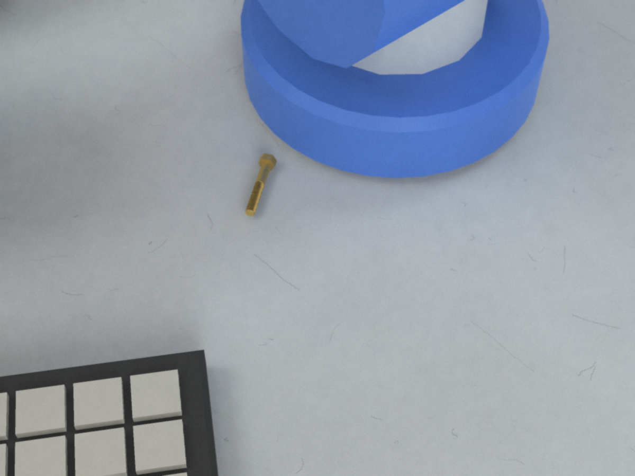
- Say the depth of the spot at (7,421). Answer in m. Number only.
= 0.353
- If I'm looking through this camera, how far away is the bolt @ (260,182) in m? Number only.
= 0.429
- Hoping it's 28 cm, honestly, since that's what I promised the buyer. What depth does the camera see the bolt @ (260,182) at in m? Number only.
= 0.429
